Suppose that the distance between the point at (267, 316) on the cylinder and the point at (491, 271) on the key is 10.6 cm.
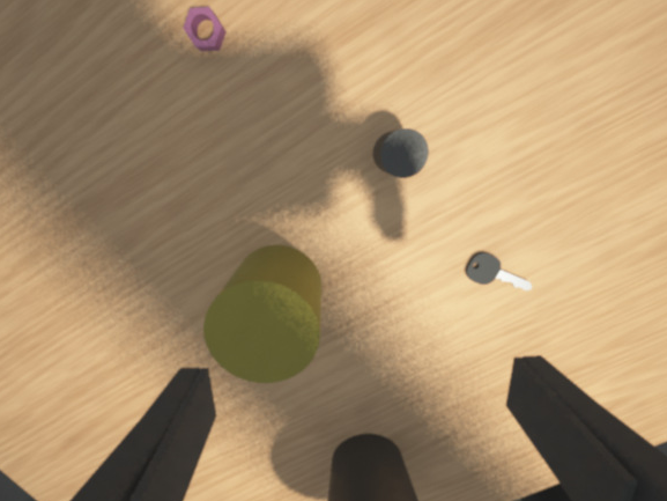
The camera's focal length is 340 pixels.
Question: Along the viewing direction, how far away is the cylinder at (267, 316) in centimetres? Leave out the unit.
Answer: 11.8

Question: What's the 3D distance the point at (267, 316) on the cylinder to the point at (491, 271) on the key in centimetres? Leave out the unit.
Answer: 10.6

